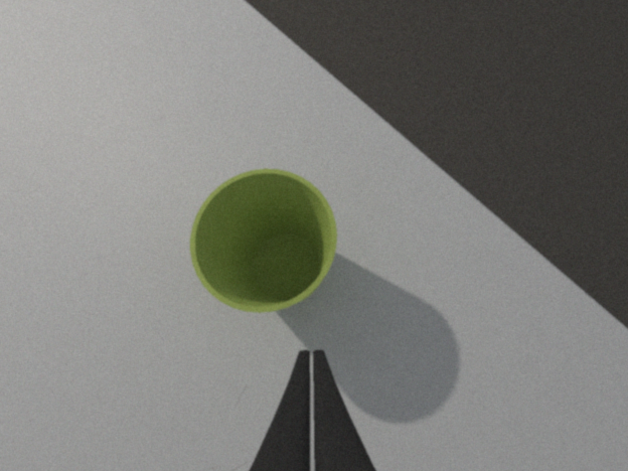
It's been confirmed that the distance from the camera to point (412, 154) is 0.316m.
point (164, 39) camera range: 0.373m
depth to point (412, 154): 0.316m
